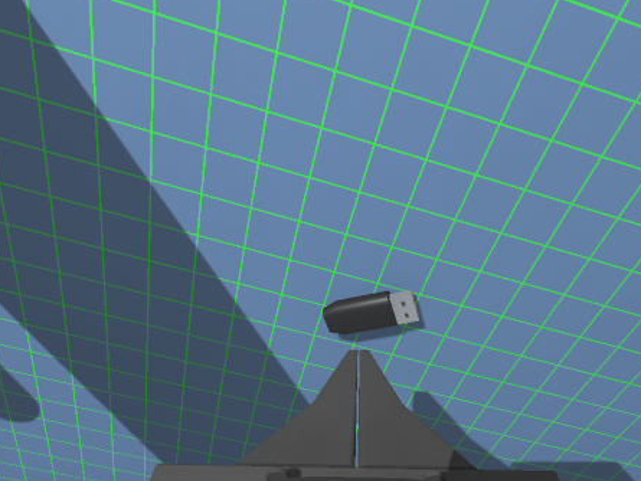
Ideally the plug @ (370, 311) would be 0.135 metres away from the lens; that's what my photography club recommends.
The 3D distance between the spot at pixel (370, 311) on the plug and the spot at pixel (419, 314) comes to 0.023 metres.
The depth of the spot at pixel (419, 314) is 0.19 metres.
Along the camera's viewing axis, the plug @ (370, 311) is 0.182 metres out.
